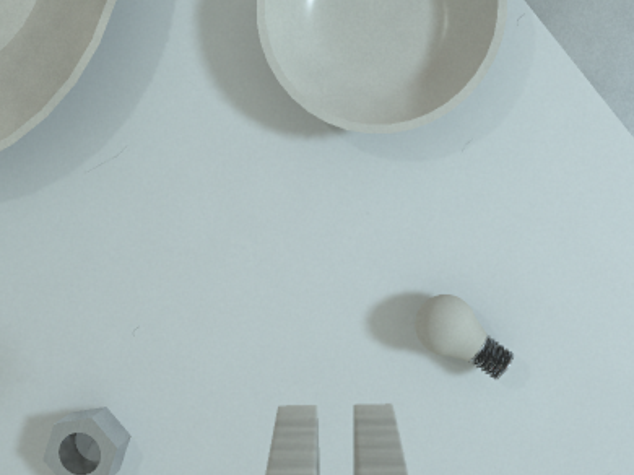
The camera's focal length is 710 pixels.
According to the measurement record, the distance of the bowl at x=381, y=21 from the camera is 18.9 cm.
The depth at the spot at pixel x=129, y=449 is 20.9 cm.
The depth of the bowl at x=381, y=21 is 18.9 cm.
